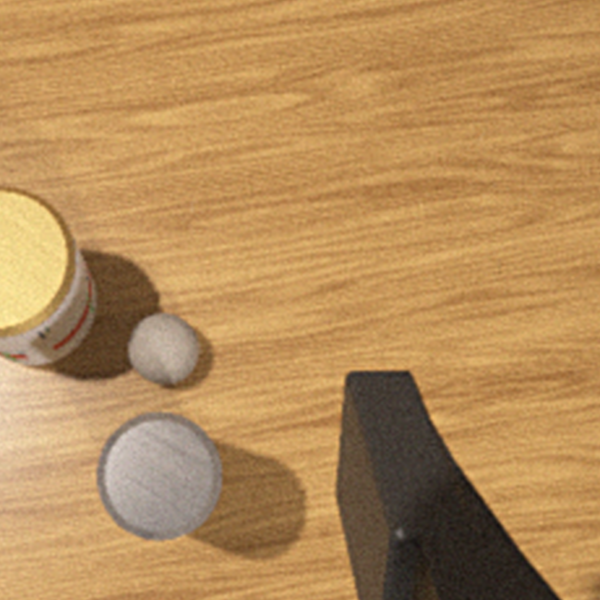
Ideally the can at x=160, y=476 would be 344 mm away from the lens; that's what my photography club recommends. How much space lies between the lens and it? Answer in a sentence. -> I'd say 359 mm.
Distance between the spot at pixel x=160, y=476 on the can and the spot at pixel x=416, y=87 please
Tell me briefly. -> Just about 315 mm.
